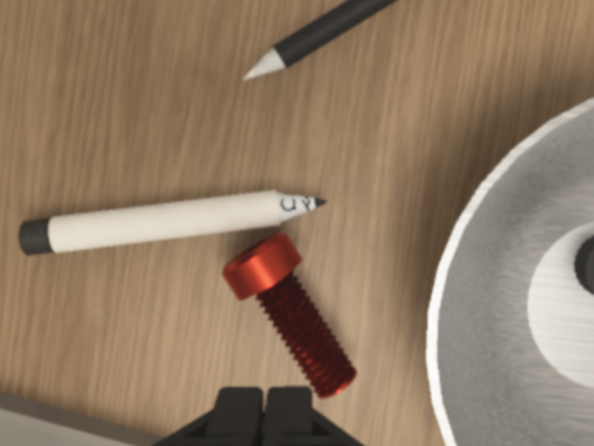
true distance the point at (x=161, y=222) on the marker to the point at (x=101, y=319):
2.1 inches
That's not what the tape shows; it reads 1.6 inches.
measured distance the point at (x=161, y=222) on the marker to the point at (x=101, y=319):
1.6 inches
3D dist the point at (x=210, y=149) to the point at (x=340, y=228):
1.9 inches
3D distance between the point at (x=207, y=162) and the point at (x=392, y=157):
2.4 inches
